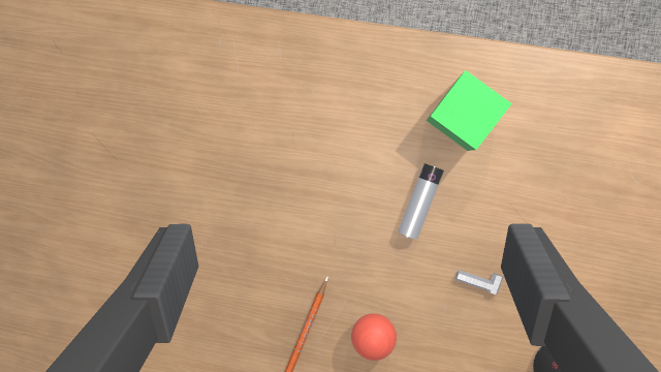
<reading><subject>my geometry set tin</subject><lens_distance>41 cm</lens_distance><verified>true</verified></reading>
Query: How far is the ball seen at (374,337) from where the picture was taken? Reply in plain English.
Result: Roughly 43.7 cm from the viewpoint.
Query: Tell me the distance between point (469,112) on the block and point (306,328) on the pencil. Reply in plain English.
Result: Roughly 23.9 cm in a straight line.
